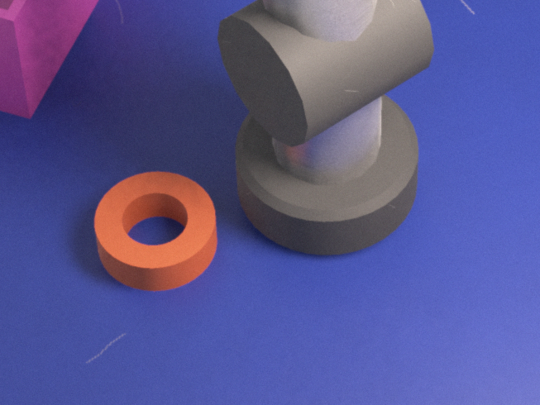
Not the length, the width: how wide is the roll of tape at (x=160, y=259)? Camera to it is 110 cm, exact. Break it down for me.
Distance = 110.0 cm (given)
Endpoints: (96, 236), (215, 226)
Size in pixels = sqrt((215 - 96)^2 + (236 - 226)^2) = 119 px
Focal length ≈ 2270 px
True size = distance * size in pixels / focal length = 110.0 * 119 / 2270 = 5.8 cm
